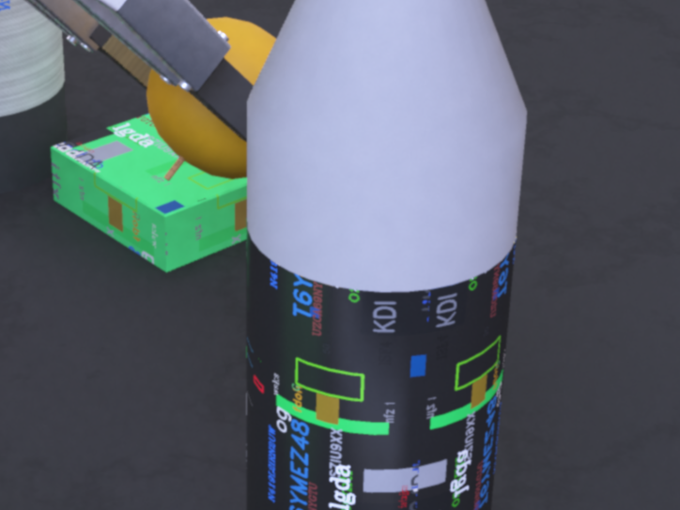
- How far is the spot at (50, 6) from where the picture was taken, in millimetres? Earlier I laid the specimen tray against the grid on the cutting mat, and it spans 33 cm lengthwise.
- 630 mm
